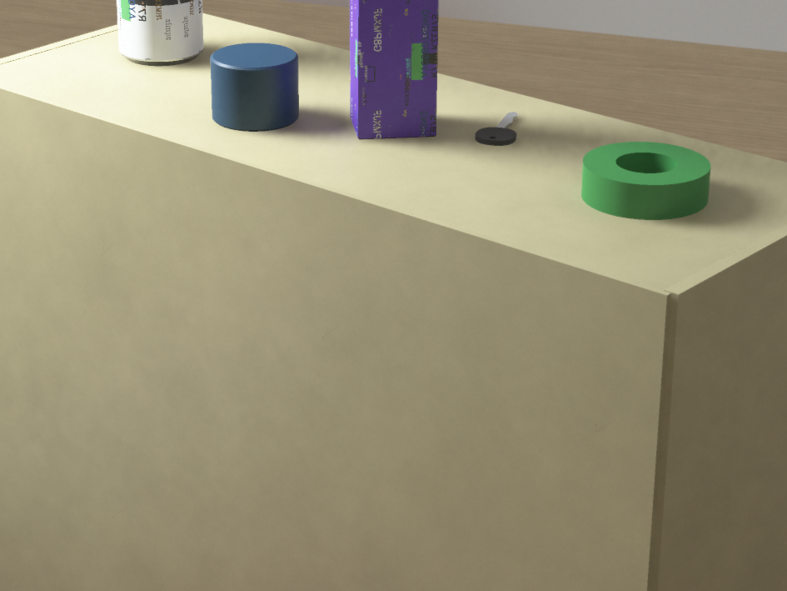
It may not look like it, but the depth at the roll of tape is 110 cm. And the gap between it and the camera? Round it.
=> That's given as 110 cm.
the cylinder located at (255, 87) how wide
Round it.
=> 5 cm wide.
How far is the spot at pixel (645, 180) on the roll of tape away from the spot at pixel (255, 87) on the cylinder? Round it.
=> I get 25 cm.
